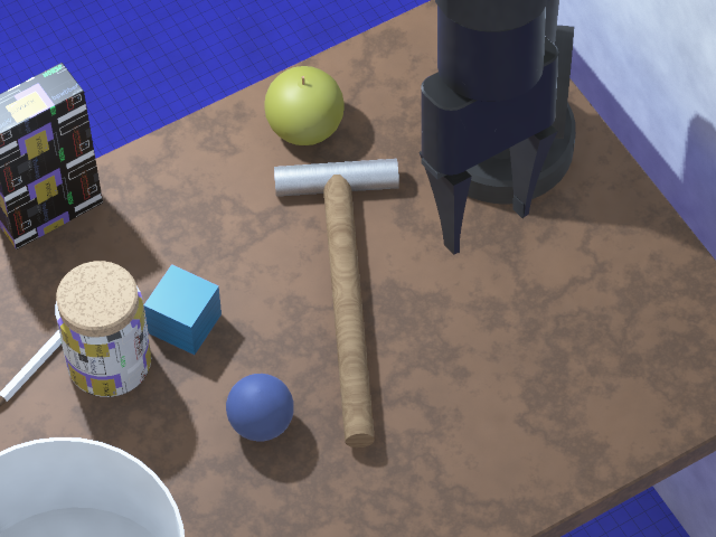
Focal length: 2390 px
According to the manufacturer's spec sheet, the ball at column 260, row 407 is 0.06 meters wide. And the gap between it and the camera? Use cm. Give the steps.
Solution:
Physical span = 6.0 cm (from the question)
Edge pixels: (226, 407), (293, 407)
Apparent span = 293 - 226 = 67 px
Depth = focal length * physical span / apparent span = 2390 * 6.0 / 67 = 214.0 cm
